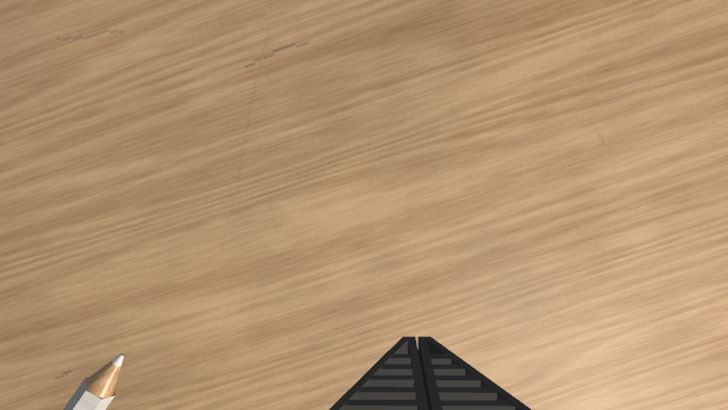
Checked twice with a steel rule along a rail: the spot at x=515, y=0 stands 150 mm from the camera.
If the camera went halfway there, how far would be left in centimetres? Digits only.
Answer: 7.5
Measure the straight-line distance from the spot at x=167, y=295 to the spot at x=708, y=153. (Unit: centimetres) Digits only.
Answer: 16.2
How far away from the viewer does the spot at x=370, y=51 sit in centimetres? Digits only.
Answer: 15.2
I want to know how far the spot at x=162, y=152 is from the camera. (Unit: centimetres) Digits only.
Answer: 15.6
